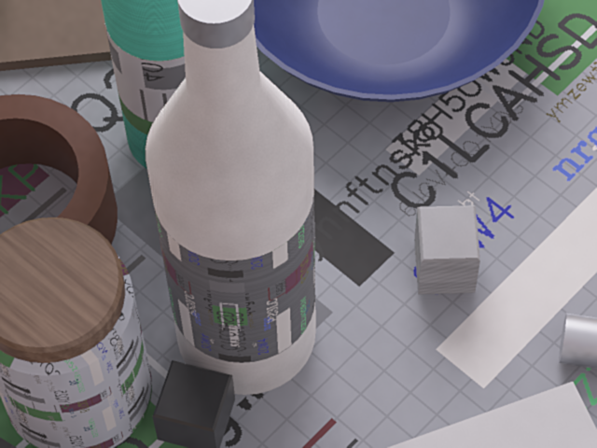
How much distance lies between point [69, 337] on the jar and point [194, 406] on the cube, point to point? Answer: 10.8 cm
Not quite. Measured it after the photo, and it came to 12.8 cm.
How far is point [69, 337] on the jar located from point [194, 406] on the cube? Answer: 12.8 cm
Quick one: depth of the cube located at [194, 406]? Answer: 103.6 cm
